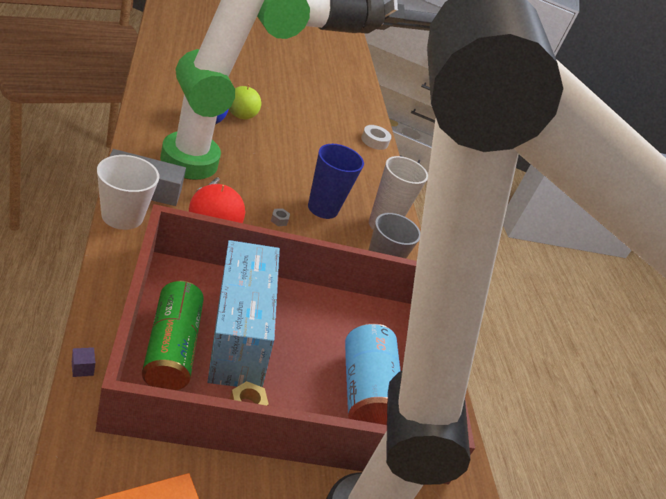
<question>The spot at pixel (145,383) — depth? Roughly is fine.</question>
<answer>Maybe 81 centimetres.</answer>
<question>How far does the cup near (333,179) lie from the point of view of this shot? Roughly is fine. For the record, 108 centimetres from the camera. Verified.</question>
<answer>Depth: 108 centimetres.</answer>
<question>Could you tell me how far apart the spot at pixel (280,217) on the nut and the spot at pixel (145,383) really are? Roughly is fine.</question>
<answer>I get 39 centimetres.</answer>
